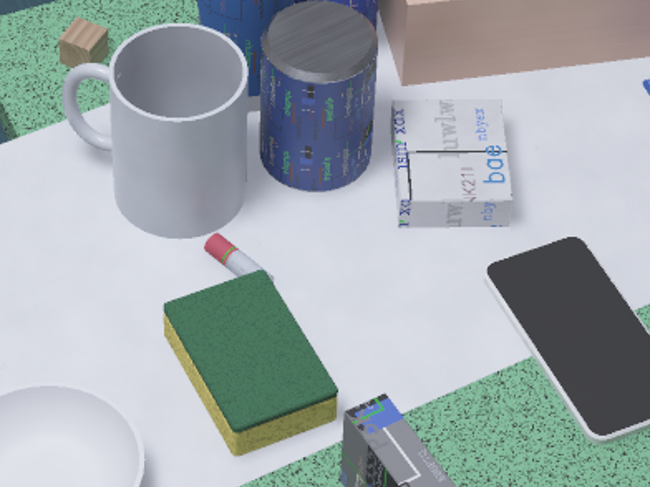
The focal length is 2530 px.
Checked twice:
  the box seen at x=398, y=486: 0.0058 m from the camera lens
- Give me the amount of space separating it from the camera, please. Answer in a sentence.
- It looks closer to 1.42 m, so I'd double-check that 0.0058 m.
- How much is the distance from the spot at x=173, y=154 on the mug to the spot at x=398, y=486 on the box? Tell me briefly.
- approx 0.28 m
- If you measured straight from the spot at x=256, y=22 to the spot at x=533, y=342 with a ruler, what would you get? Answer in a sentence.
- I get 0.28 m.
